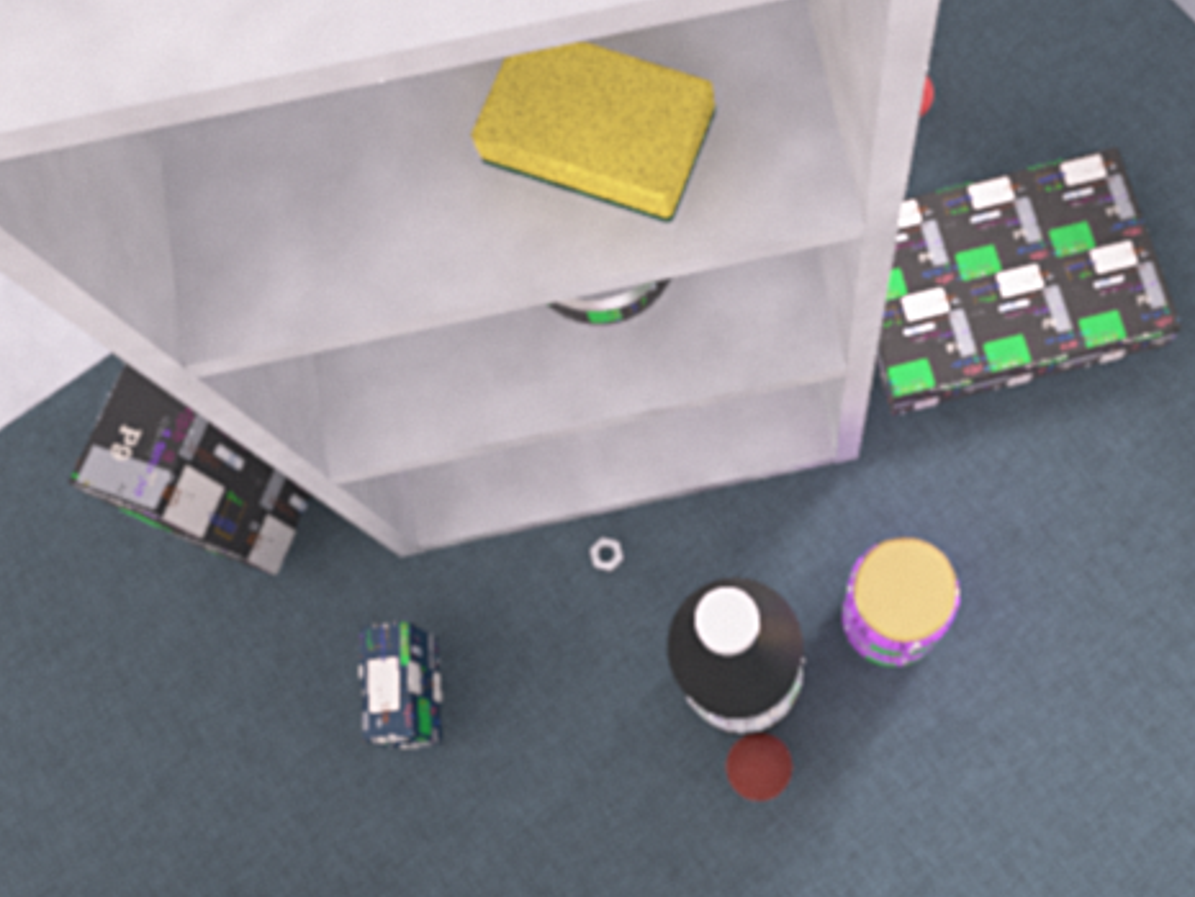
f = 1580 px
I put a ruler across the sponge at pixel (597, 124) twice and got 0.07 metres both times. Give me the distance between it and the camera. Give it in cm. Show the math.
Actual size ~ 7.0 cm (given)
Endpoints: (570, 191), (616, 52)
Size in the image = sqrt((616 - 570)**2 + (191 - 52)**2) = 146 px
Distance from the camera = focal length * actual size / size in the image = 1580 * 7.0 / 146 = 75.8 cm
